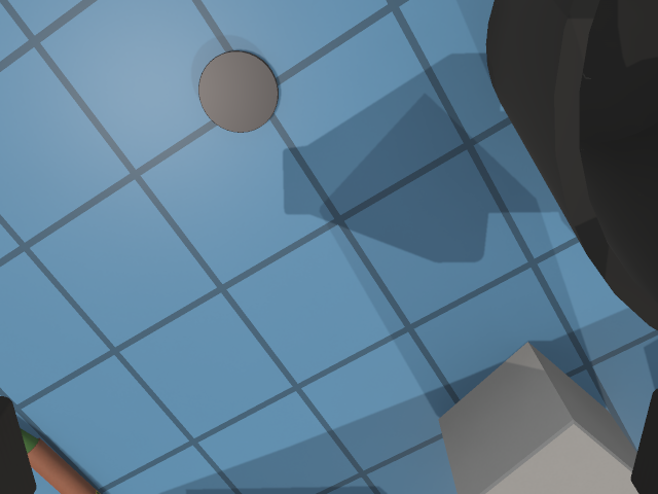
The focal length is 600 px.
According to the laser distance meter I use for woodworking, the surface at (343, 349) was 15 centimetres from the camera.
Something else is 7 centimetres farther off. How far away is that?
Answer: 22 centimetres
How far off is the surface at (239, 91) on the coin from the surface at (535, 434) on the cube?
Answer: 9.5 centimetres
